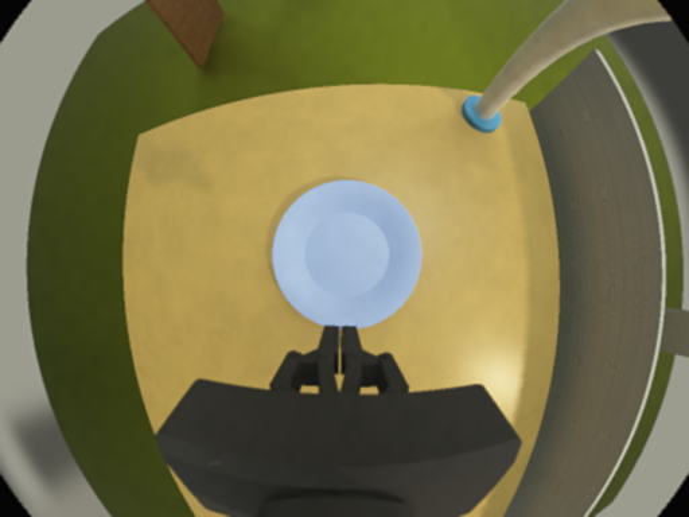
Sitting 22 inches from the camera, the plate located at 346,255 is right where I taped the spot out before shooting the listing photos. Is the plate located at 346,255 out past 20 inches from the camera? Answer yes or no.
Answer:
Yes
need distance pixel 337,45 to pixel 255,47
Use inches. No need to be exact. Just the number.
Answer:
33
